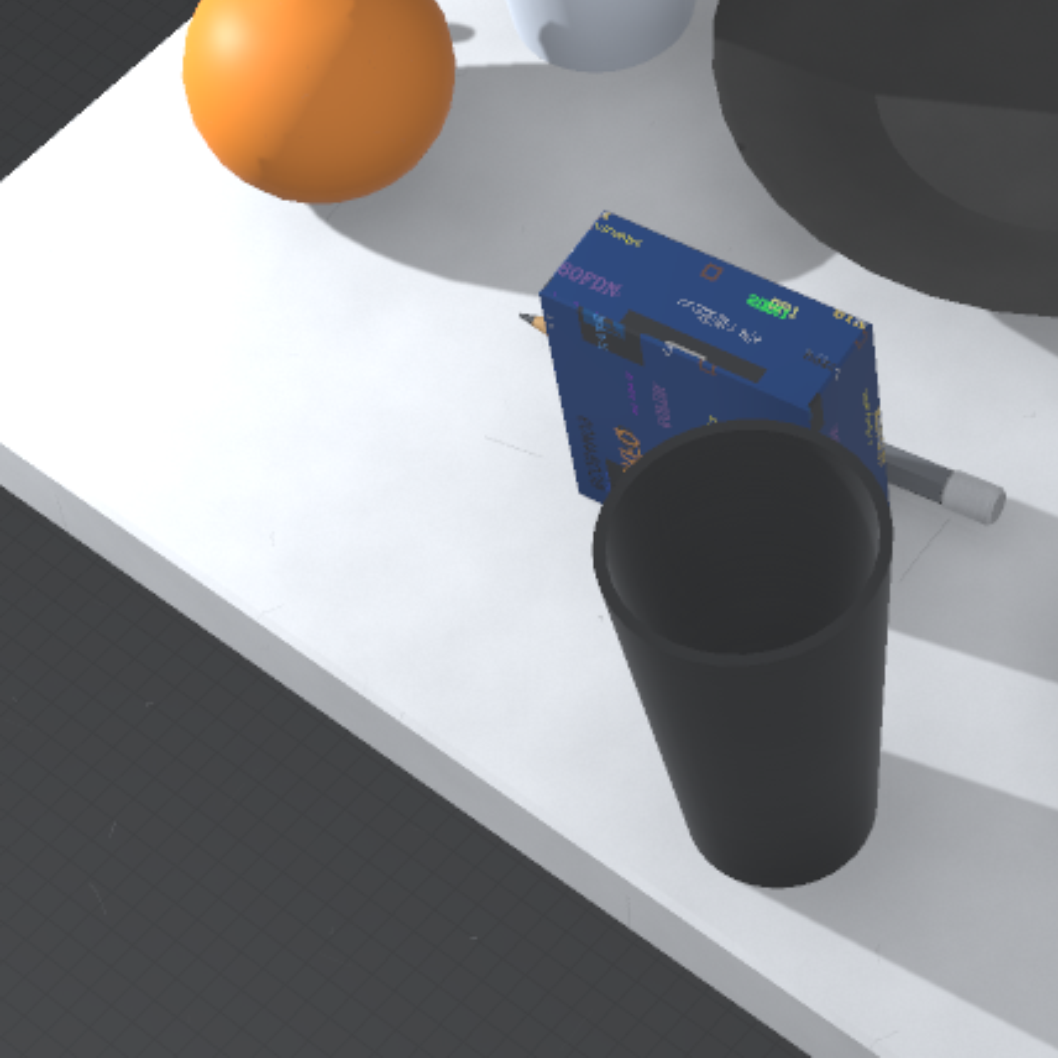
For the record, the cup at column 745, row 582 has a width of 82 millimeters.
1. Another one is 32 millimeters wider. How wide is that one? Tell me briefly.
That would be 114 millimeters.
